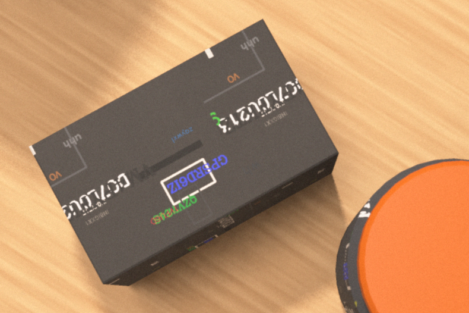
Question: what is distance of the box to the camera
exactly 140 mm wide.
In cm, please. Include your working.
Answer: Real span ≈ 14.0 cm (as stated)
Endpoints: (68, 221), (304, 92)
Apparent span = √((304 - 68)² + (221 - 92)²) = 269 px
Focal length ≈ 1020 px
Distance = focal length · real span / apparent span = 1020 · 14.0 / 269 = 53.1 cm
